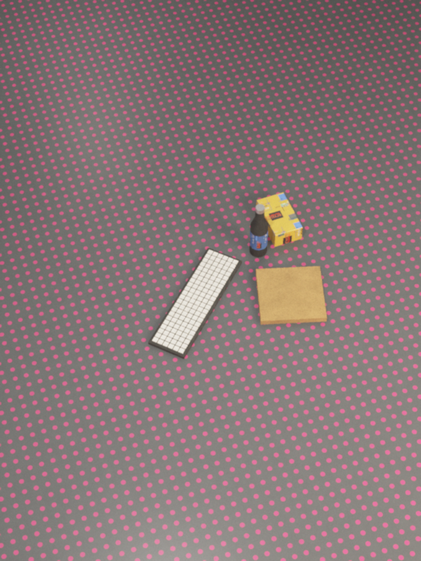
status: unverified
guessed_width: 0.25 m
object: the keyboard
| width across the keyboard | 0.13 m |
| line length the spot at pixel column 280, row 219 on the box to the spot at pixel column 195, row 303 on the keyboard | 0.43 m |
